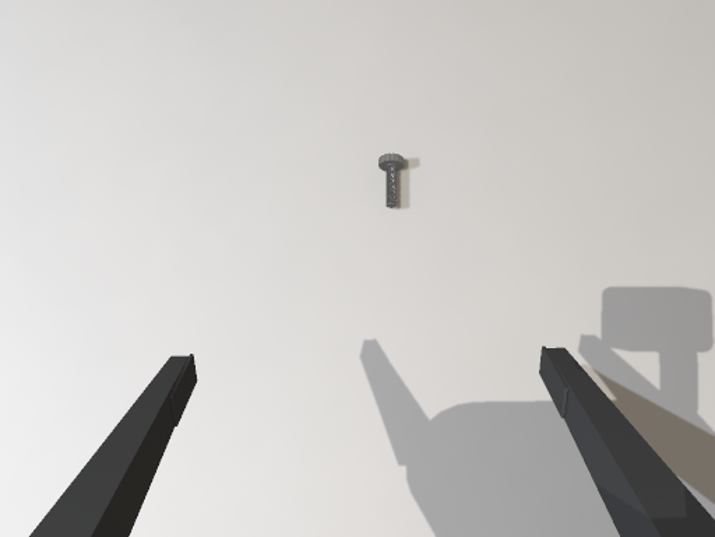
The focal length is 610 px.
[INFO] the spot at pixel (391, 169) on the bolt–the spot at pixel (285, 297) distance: 9.1 cm
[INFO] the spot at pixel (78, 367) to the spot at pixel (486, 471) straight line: 22 cm
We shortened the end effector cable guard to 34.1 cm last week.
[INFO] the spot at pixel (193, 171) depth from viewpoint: 35.9 cm
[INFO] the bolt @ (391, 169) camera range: 33.7 cm
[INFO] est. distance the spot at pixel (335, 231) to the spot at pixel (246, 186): 6 cm
